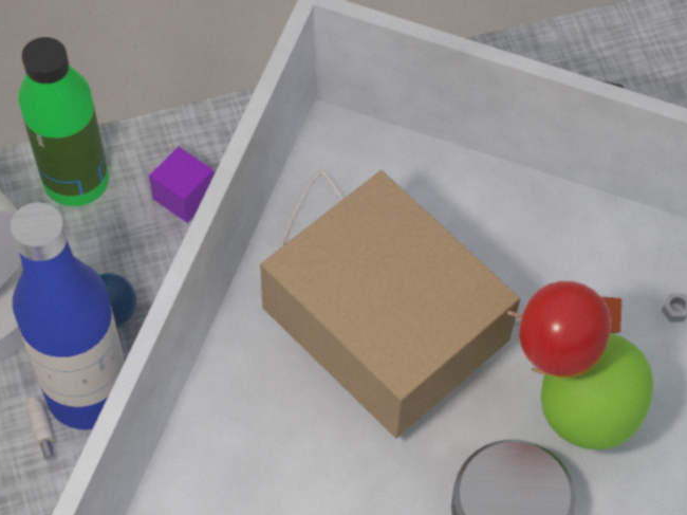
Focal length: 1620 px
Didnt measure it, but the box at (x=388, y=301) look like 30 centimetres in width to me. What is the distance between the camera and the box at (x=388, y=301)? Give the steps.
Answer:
Actual span: about 15.3 cm
Endpoints: (310, 224), (466, 376)
Apparent span = sqrt((466 - 310)^2 + (376 - 224)^2) = 218 px
Distance = focal length * actual span / apparent span = 1620 * 15.3 / 218 = 113.7 cm
